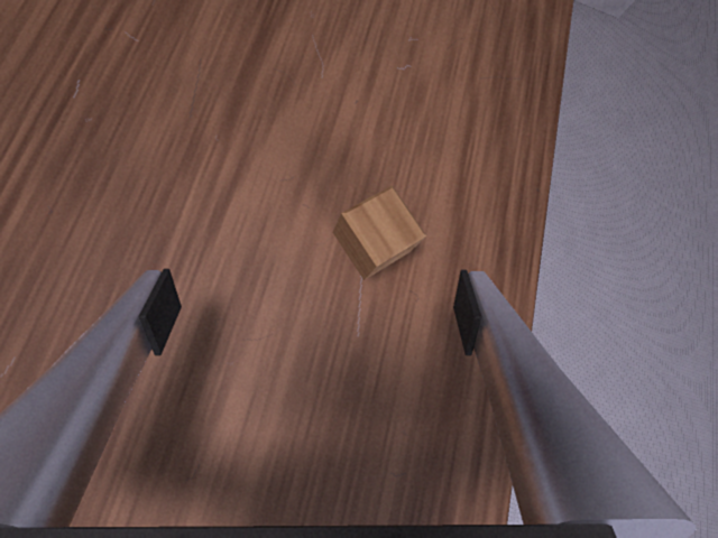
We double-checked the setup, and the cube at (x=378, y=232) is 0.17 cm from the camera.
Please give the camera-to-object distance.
I think there's been a mix-up: it looks like 0.175 metres, not 0.17 cm.
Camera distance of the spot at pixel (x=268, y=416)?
Approximately 0.174 metres
